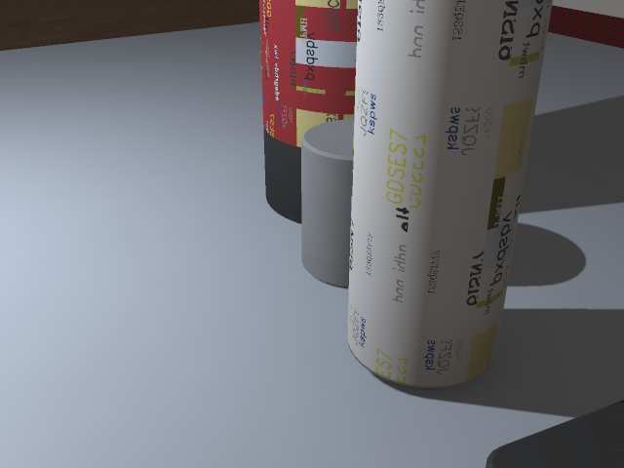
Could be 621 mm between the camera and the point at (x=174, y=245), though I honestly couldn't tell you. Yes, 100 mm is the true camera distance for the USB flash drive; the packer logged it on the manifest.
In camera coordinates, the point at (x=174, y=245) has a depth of 317 mm.
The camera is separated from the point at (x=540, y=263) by 303 mm.
